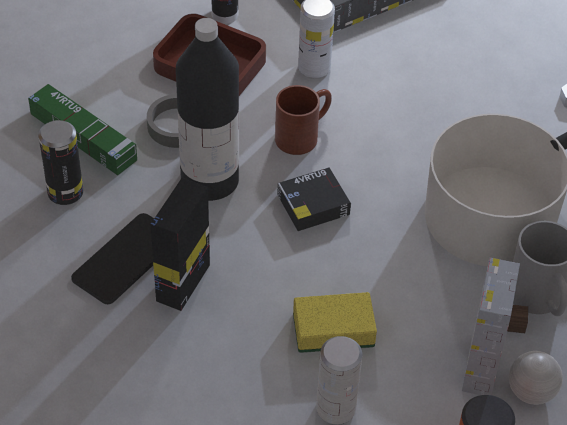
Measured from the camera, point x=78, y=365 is 193 centimetres away.
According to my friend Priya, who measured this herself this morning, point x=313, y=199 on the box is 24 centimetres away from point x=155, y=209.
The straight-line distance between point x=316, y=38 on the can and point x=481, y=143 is 32 centimetres.
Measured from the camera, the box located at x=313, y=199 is 213 centimetres away.
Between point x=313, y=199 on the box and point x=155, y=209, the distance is 24 centimetres.
